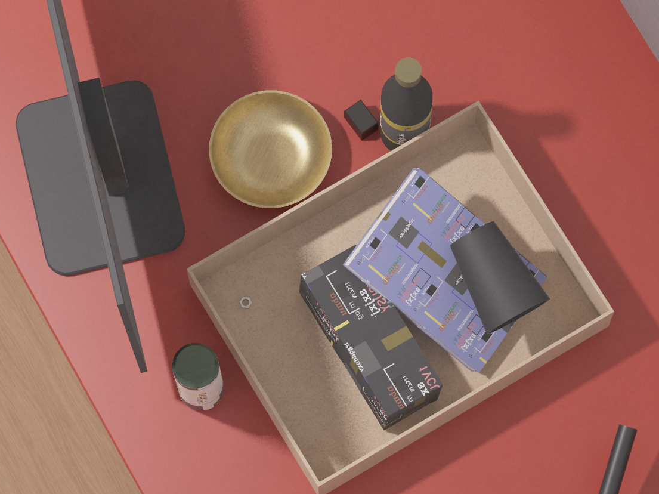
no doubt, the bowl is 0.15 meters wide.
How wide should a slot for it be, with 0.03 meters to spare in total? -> 0.18 meters
